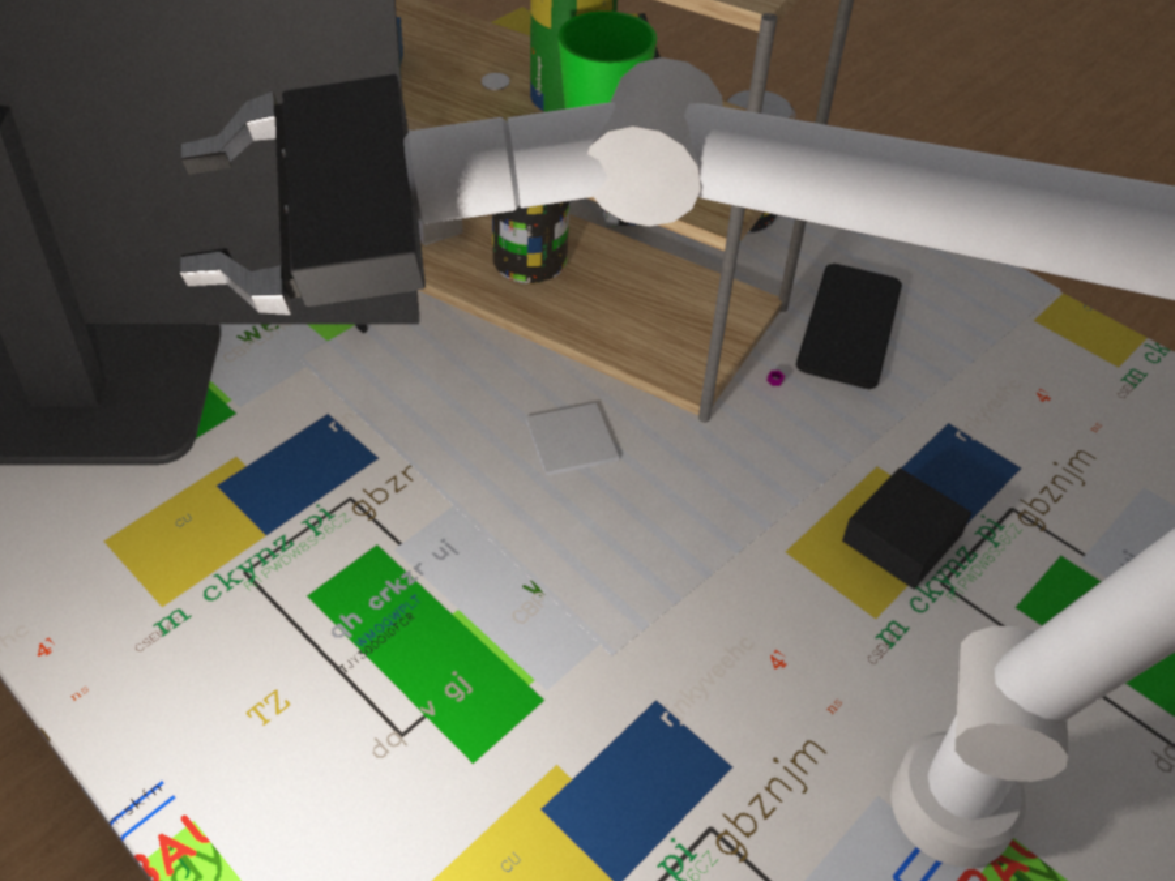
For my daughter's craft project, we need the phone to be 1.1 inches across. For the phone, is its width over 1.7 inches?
yes
